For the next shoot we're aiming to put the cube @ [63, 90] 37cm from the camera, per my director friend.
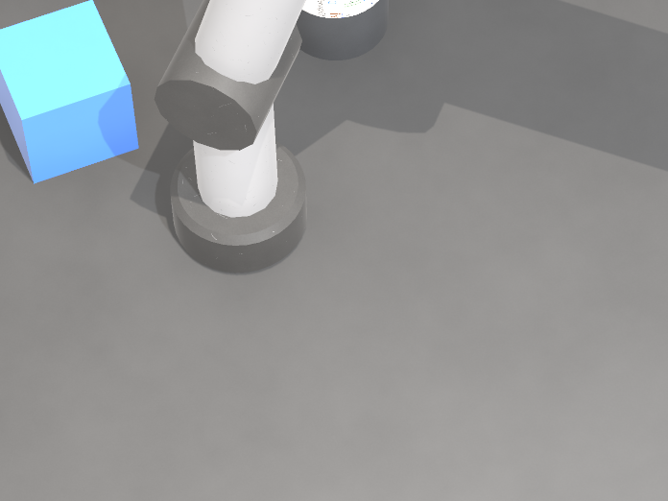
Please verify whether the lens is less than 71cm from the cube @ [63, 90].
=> No
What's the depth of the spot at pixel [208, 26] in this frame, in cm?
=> 135cm
